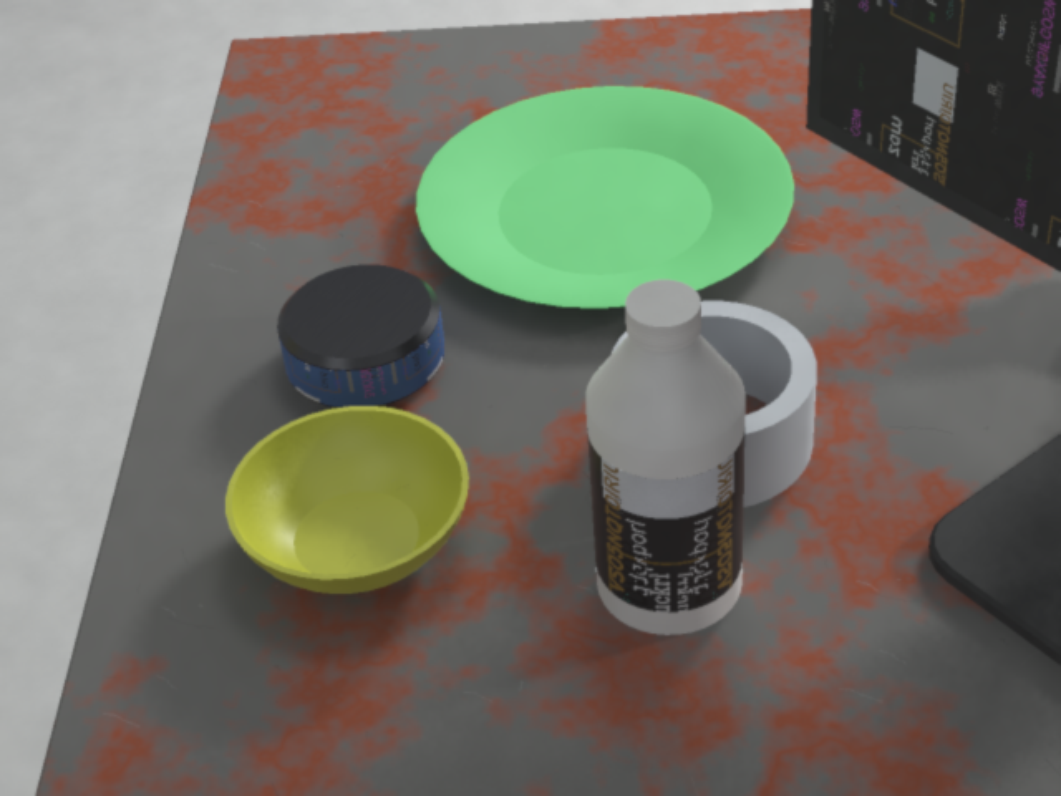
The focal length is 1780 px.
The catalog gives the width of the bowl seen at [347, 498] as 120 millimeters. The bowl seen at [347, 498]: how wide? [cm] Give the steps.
Real size ≈ 12.0 cm (as stated)
Answer: 12.0 cm
